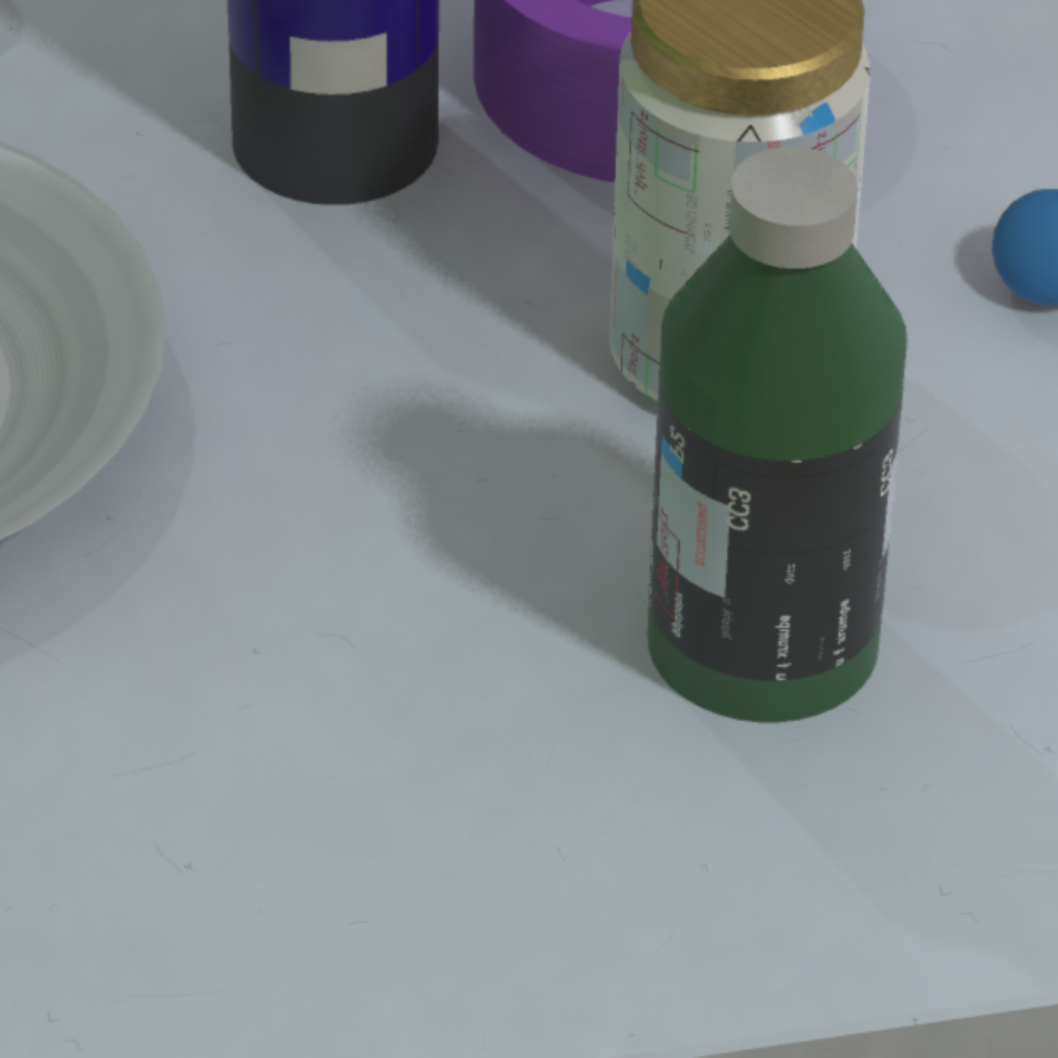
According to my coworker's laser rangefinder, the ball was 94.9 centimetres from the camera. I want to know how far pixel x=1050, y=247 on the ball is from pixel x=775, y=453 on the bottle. 14.2 centimetres
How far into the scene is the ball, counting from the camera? 94.9 centimetres
